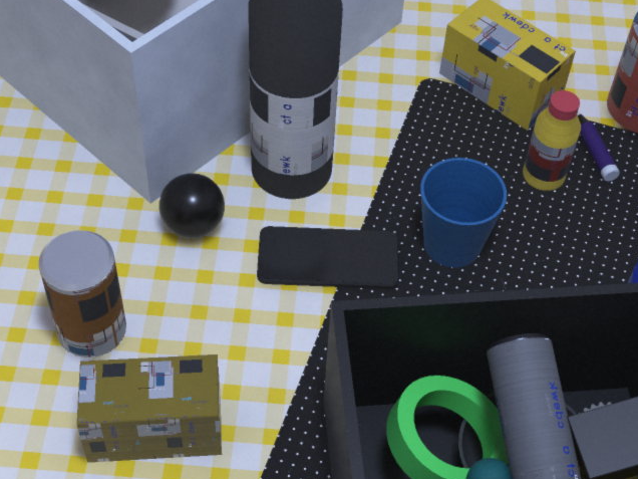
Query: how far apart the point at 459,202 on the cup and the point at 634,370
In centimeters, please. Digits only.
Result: 24.8
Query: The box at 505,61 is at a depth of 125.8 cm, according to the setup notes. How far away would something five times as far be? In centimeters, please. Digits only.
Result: 629
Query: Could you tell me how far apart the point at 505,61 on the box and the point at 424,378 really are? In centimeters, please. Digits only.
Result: 41.8
